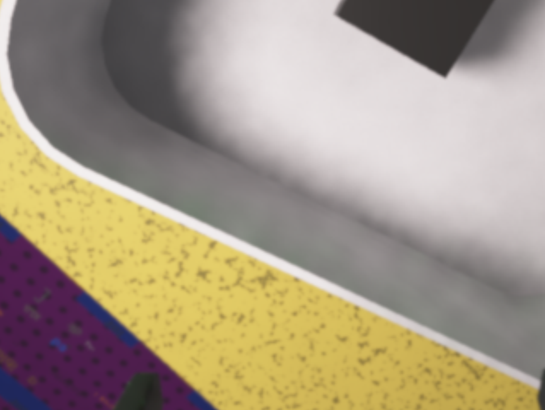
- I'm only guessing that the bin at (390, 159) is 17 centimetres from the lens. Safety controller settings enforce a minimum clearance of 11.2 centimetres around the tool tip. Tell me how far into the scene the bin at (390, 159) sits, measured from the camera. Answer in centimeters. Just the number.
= 21.9
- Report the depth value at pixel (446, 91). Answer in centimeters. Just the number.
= 20.8
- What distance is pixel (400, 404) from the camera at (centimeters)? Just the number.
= 26.4
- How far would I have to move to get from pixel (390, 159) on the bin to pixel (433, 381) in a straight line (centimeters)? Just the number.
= 11.5
